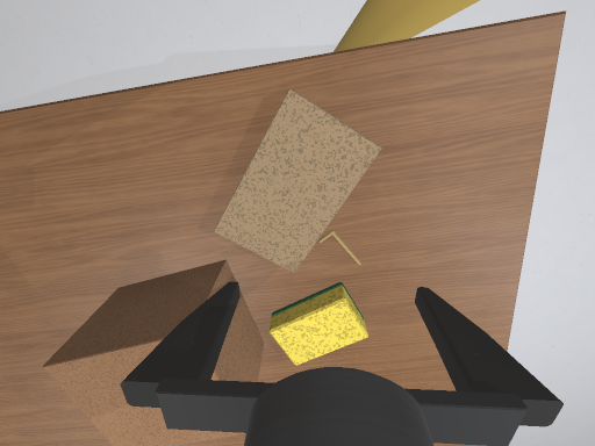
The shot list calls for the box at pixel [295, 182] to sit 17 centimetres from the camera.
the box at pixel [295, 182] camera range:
23.1 centimetres
